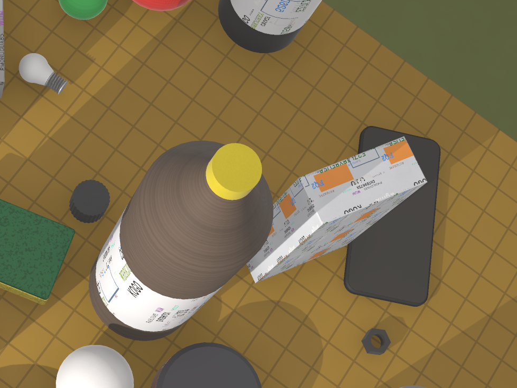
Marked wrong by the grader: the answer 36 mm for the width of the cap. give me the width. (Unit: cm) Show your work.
Distance ≈ 102.0 cm
Edges: (73, 193), (105, 209)
Span in the image = √((105 − 73)² + (209 − 193)²) = 36 px
Focal length ≈ 1280 px
Physical span = distance × span in the image / focal length = 102.0 × 36 / 1280 = 2.9 cm
